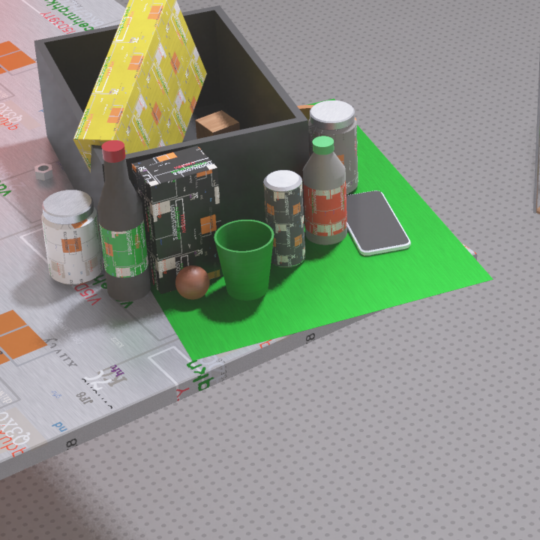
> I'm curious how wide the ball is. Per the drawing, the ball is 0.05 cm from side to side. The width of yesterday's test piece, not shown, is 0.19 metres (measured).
I think there's been a mix-up: it looks like 0.05 metres, not 0.05 cm.
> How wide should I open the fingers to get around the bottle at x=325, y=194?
0.06 metres or so.
